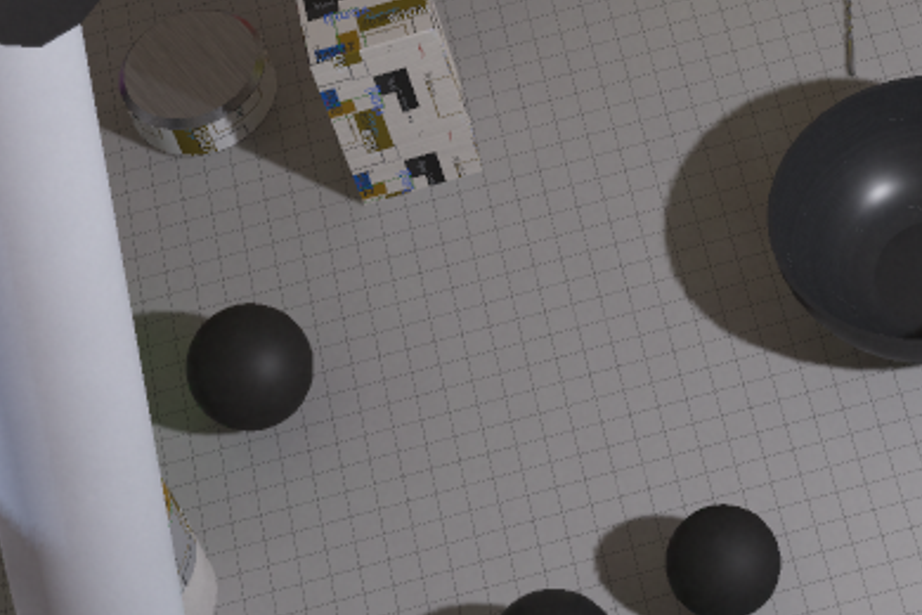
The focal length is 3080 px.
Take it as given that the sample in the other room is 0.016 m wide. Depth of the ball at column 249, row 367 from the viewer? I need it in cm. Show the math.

True size ≈ 6.4 cm
Endpoints: (187, 366), (313, 366)
Size in pixels = 313 - 187 = 126 px
Distance from the camera = focal length · true size / size in pixels = 3080 · 6.4 / 126 = 156.4 cm
